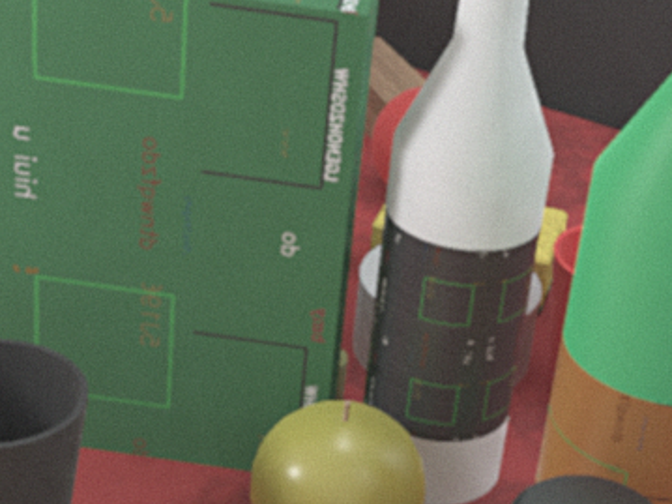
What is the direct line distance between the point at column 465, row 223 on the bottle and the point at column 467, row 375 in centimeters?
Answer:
~8.4cm
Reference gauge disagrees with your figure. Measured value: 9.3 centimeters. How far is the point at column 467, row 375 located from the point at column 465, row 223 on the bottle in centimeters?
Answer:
9.3cm
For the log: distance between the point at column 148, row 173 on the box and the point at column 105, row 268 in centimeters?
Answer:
~6.4cm
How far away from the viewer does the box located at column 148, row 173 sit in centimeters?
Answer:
~87.2cm
